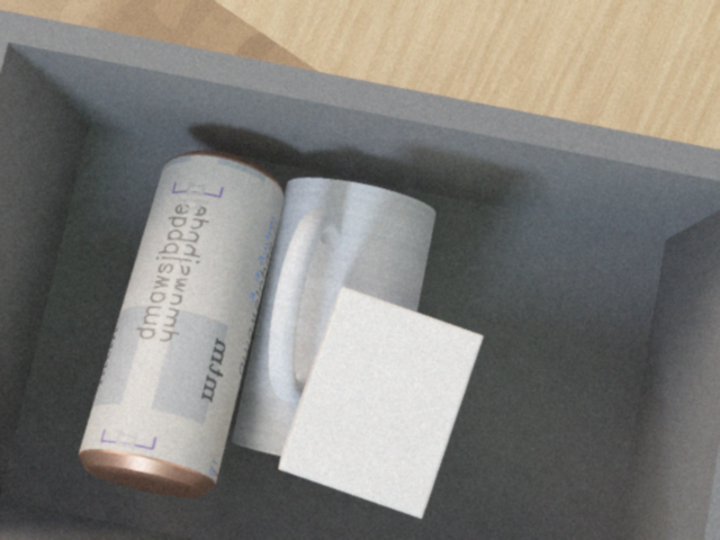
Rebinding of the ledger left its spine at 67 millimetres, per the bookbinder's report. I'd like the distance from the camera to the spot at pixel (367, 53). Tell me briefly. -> 513 millimetres from the camera.
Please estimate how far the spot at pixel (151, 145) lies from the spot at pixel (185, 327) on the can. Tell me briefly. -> ~132 millimetres
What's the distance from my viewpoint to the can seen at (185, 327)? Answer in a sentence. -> That's 403 millimetres.
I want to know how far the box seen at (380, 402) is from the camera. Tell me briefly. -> Close to 355 millimetres.
